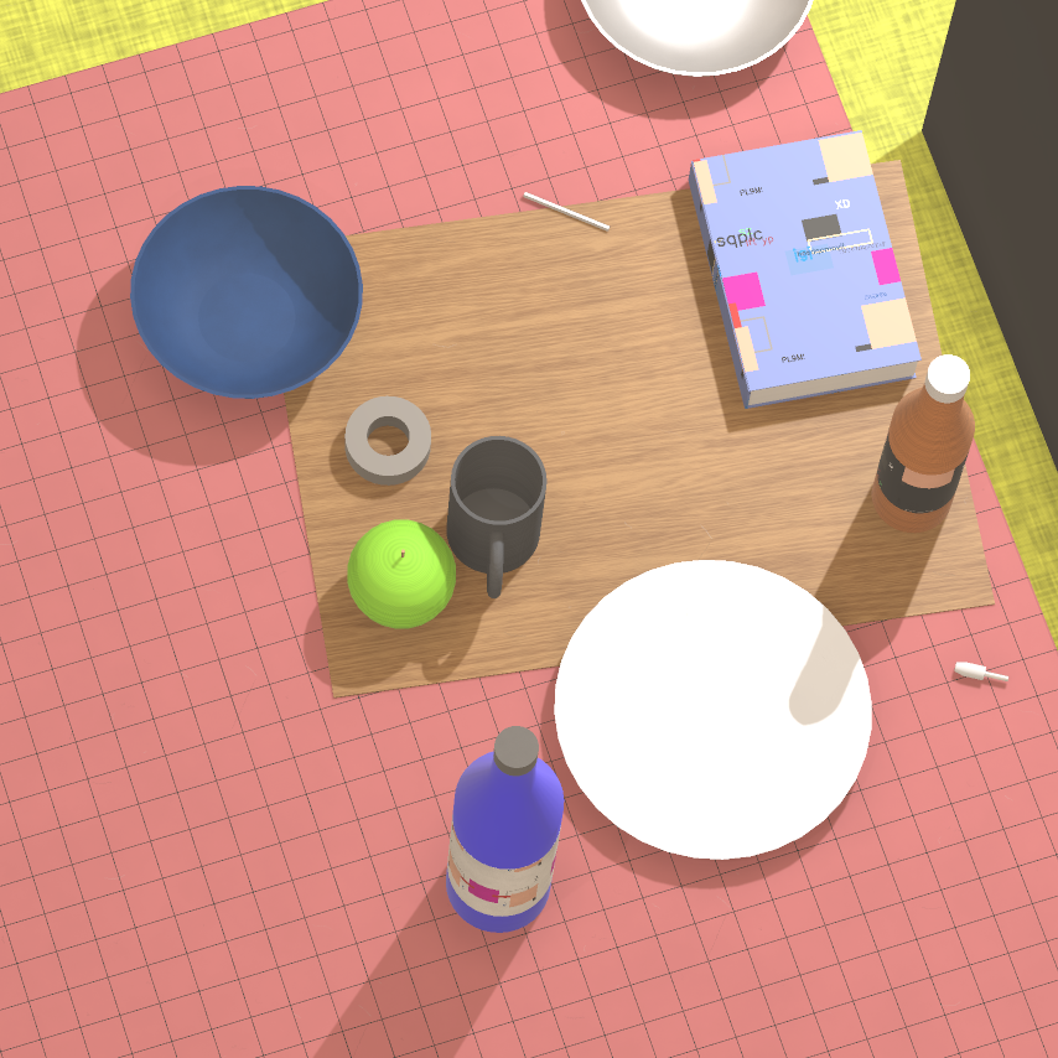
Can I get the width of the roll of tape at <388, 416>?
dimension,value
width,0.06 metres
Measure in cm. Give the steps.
True span: about 6.0 cm, as given
Answer: 6.0 cm
